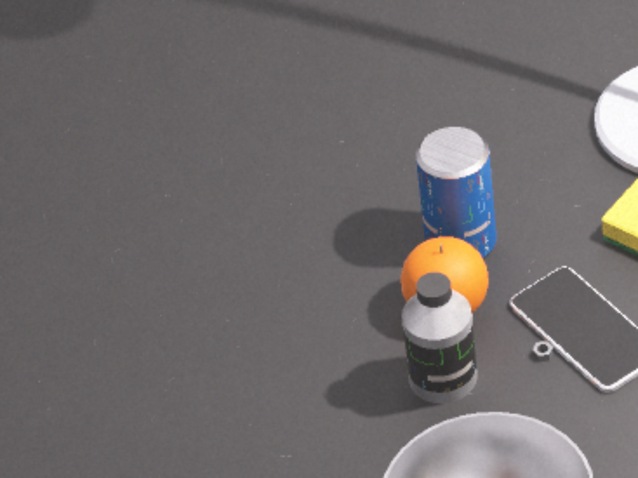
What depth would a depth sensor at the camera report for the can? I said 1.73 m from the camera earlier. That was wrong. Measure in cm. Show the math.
Actual size ≈ 6.3 cm
Edges: (421, 196), (490, 190)
Size in pixels = √((490 - 421)² + (196 - 190)²) = 69 px
Focal length ≈ 3070 px
Distance = focal length · actual size / size in pixels = 3070 · 6.3 / 69 = 280.3 cm
